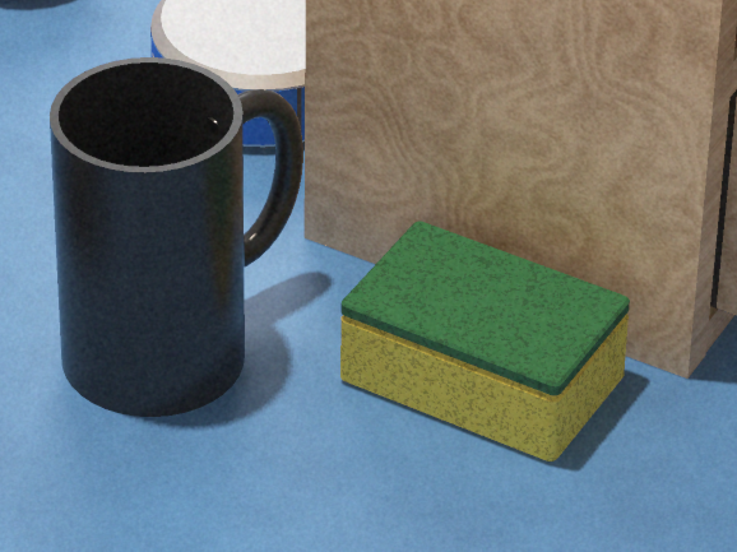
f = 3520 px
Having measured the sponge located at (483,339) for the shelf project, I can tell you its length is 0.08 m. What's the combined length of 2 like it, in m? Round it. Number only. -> 0.16
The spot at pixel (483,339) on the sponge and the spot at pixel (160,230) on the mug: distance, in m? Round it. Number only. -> 0.1
